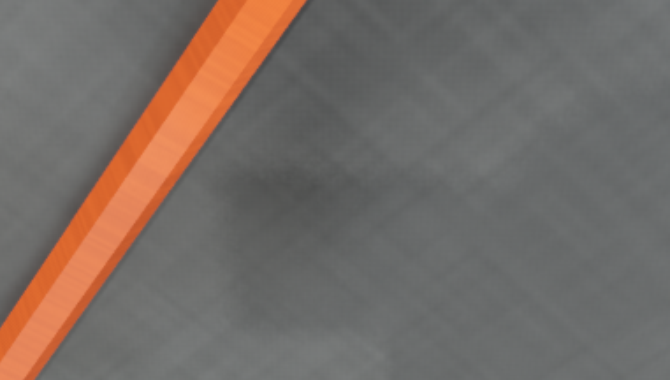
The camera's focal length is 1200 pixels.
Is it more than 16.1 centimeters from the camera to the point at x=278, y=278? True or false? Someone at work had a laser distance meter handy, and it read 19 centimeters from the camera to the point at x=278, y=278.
true
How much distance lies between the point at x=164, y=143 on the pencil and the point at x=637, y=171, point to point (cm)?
roughly 6.8 centimeters
